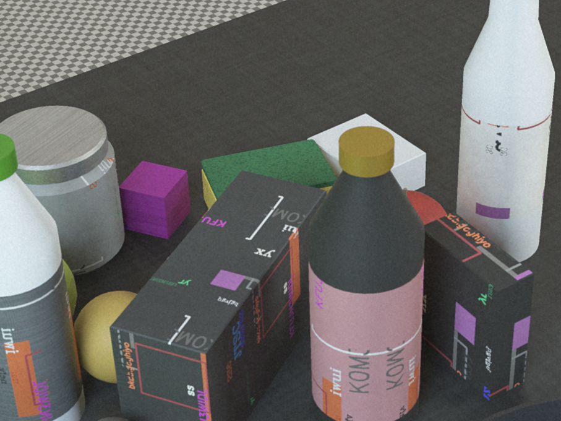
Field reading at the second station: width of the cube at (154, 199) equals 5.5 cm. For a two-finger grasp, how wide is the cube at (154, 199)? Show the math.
Physical span ~ 5.5 cm (your figure)
So the width is 5.5 cm.
